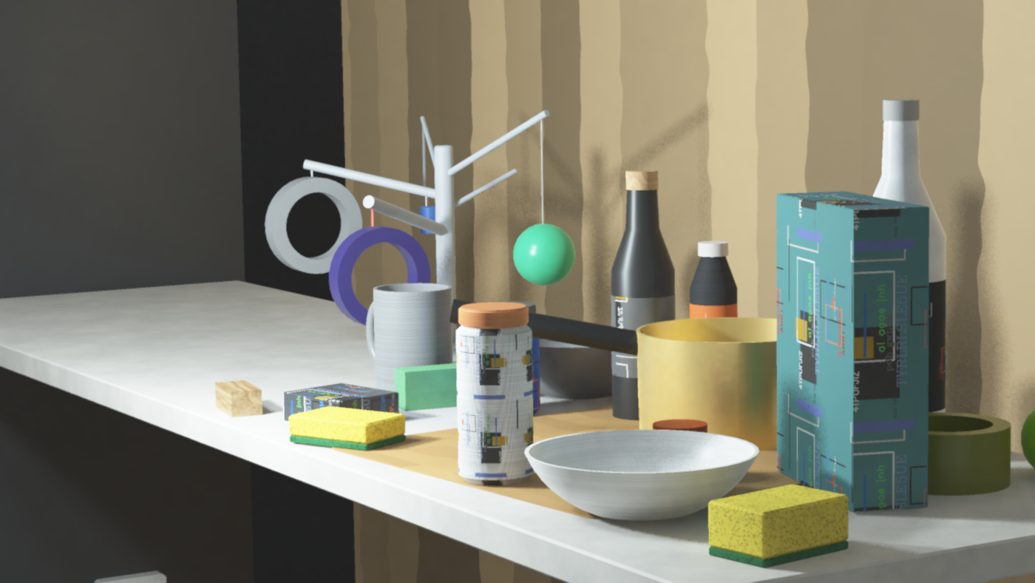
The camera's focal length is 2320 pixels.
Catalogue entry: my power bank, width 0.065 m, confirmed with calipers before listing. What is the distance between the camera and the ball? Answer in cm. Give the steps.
True size ≈ 6.6 cm
Opposite edges: (513, 254), (574, 254)
Size in pixels = 574 − 513 = 61 px
Depth = focal length × true size / size in pixels = 2320 × 6.6 / 61 = 251.0 cm
